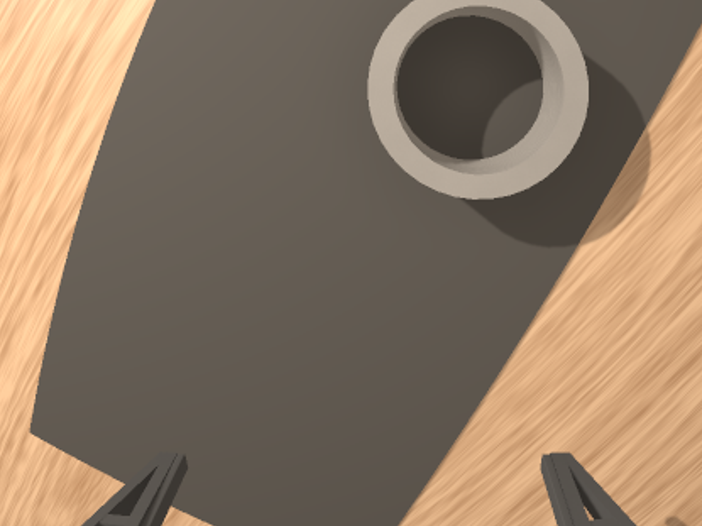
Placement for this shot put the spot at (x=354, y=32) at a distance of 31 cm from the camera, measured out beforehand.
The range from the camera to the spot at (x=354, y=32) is 31 cm.
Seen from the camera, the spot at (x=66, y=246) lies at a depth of 36.5 cm.
